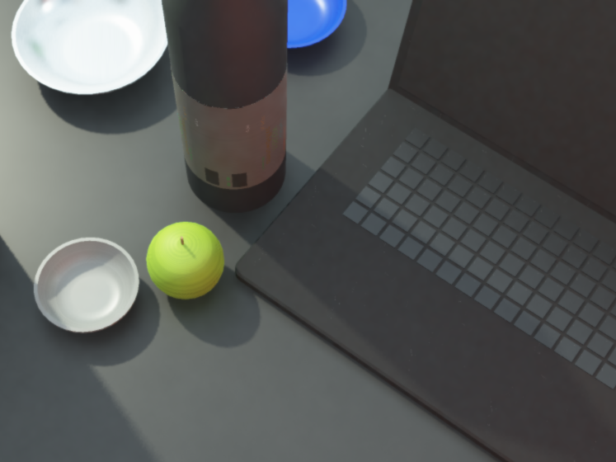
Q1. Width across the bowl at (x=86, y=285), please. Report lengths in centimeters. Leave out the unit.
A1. 8

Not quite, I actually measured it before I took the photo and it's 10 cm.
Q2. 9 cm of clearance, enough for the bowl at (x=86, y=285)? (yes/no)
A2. no

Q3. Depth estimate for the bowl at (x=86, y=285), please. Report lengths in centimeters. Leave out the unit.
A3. 104

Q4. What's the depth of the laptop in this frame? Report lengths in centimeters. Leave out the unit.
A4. 105

